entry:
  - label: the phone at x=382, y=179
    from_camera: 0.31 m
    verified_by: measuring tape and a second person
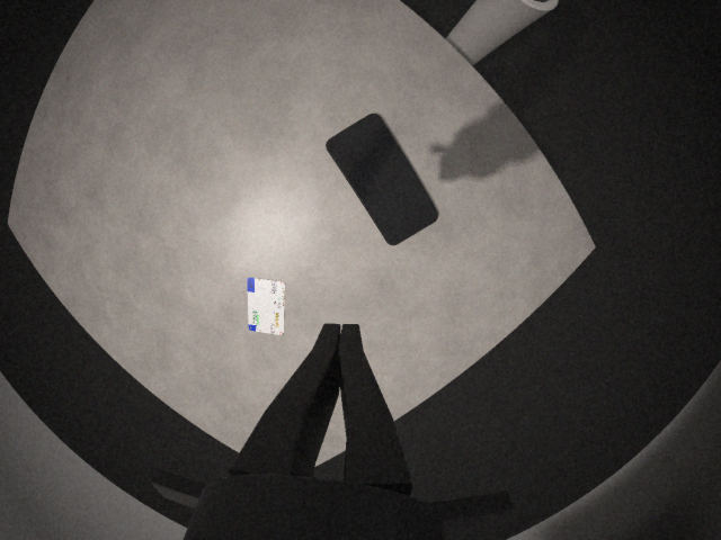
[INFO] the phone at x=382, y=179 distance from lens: 0.31 m
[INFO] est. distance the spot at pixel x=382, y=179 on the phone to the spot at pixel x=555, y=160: 0.99 m
